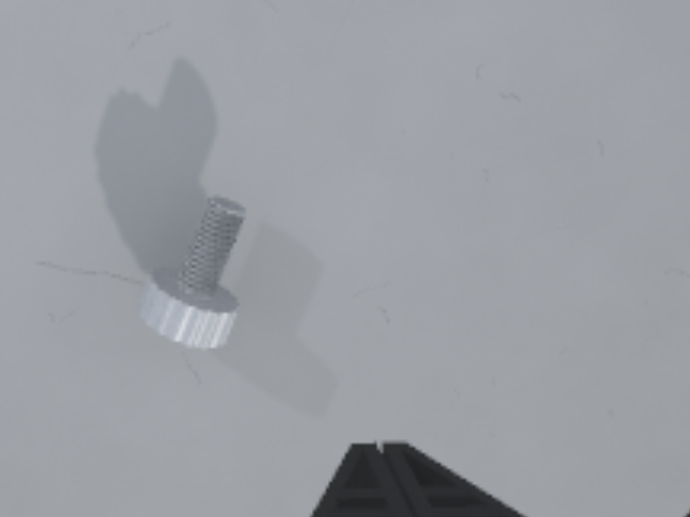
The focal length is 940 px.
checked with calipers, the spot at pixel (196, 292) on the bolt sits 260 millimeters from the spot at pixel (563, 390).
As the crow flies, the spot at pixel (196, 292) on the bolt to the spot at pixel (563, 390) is 260 millimeters.
